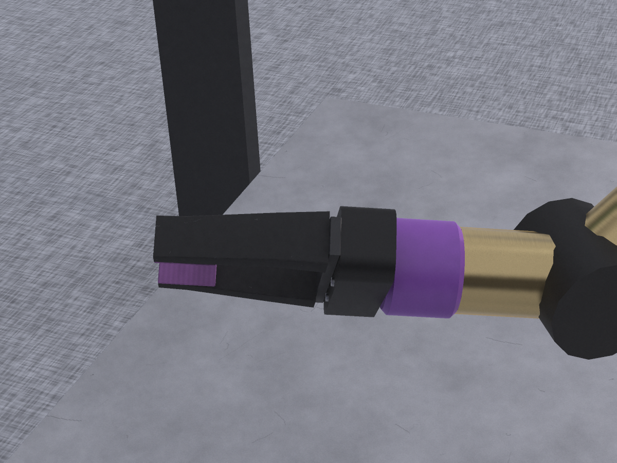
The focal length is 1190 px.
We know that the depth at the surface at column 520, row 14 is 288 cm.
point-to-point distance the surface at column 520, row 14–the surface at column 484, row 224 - 196 cm
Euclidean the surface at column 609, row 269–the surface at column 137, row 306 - 145 cm
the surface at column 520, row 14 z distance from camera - 288 cm
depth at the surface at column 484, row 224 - 102 cm
